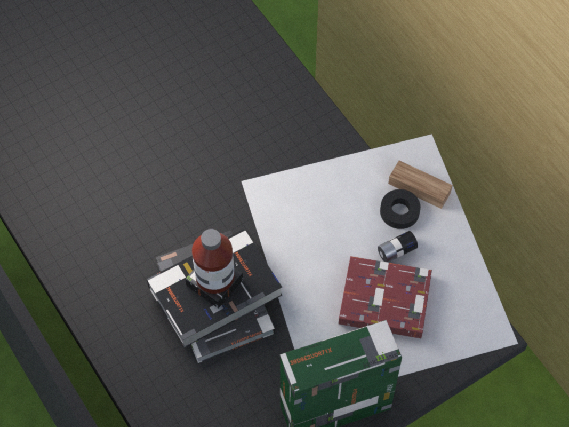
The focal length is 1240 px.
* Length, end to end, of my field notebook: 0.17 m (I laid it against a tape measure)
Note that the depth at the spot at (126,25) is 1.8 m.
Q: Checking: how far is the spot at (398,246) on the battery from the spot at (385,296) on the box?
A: 0.07 m
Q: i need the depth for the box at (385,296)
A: 1.57 m
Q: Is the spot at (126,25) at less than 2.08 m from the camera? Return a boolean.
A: true
